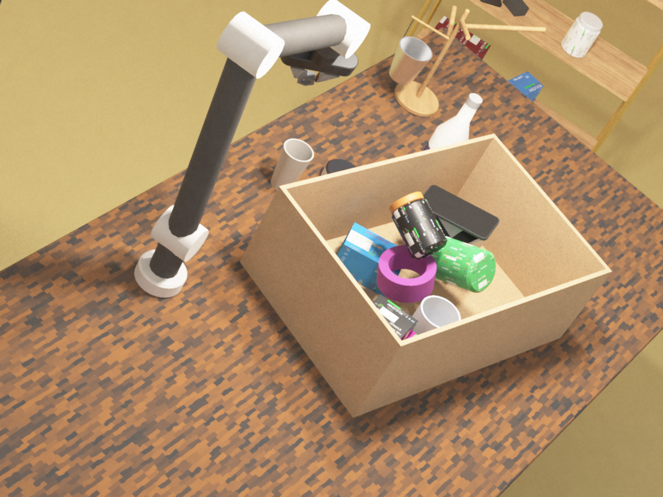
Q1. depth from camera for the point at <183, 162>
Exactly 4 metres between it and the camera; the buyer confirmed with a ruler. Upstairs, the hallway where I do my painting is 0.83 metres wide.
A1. 4 metres

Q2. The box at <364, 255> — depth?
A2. 2.9 metres

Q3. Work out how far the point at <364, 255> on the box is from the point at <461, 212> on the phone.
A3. 0.2 metres

